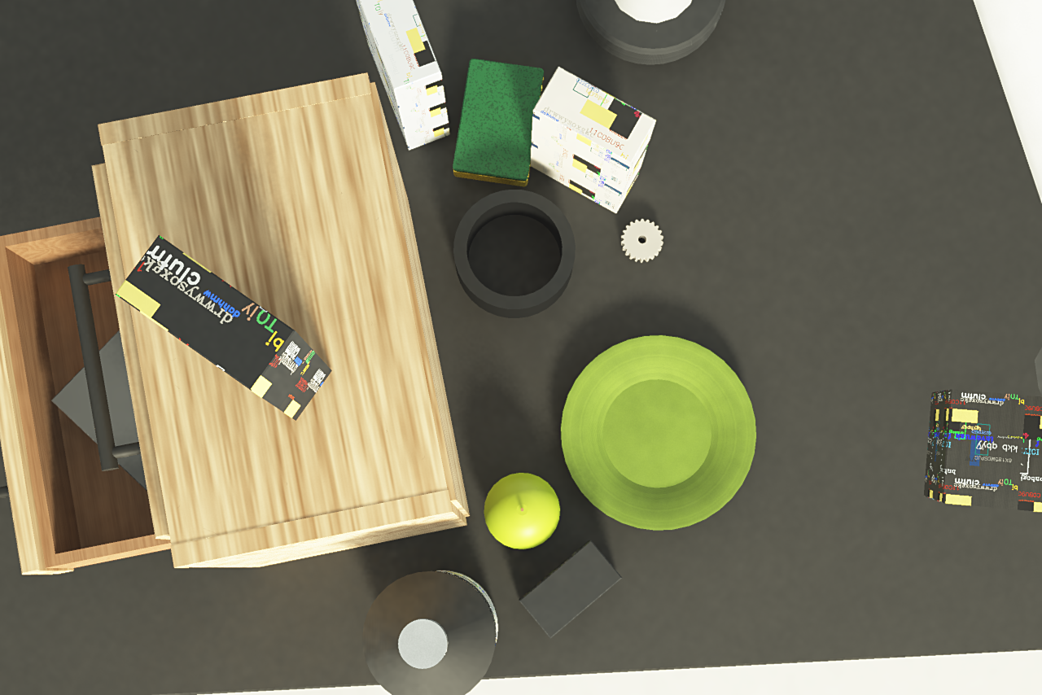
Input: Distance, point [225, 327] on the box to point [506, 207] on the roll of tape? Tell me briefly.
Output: Around 20.9 in, point to point.
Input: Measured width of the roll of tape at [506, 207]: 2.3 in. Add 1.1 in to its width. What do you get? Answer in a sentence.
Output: That would be 3.4 in.
